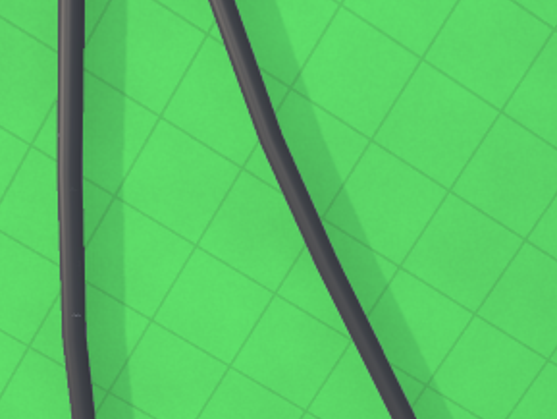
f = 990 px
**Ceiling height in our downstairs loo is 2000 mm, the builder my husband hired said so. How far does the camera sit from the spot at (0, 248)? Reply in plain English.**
204 mm.

